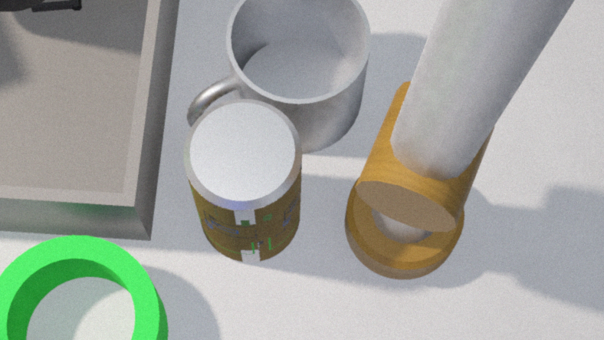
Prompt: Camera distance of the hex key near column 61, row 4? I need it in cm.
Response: Roughly 71 cm.

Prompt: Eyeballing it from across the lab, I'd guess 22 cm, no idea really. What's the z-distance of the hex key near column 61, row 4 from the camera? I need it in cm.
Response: Roughly 71 cm.

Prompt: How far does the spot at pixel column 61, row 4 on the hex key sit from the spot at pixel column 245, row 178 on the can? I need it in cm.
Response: Roughly 24.5 cm.

